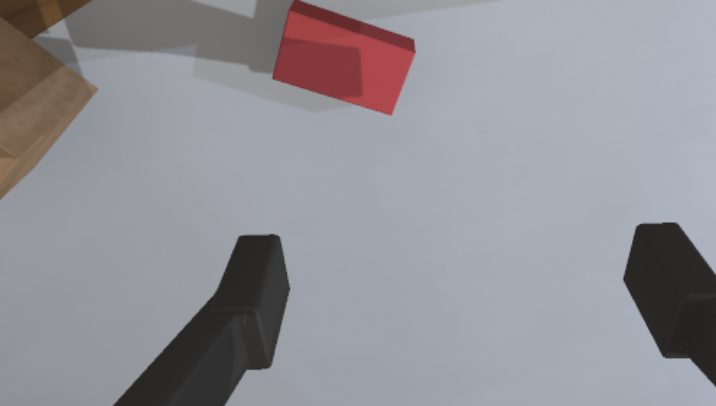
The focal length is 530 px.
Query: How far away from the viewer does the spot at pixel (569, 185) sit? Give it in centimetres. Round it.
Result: 21 cm
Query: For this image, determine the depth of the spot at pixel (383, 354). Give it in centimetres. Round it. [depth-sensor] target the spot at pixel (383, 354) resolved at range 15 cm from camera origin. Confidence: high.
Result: 15 cm
